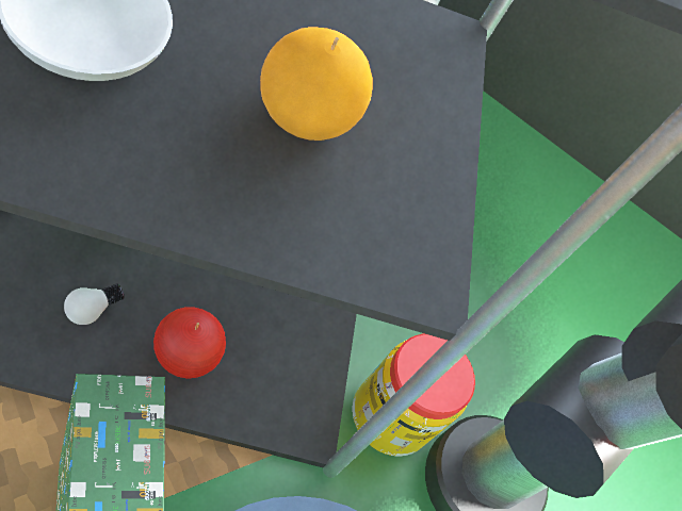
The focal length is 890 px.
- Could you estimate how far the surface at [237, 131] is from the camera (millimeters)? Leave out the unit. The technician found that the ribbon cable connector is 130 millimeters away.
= 630
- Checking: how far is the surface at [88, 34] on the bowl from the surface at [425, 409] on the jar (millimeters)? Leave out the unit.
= 417
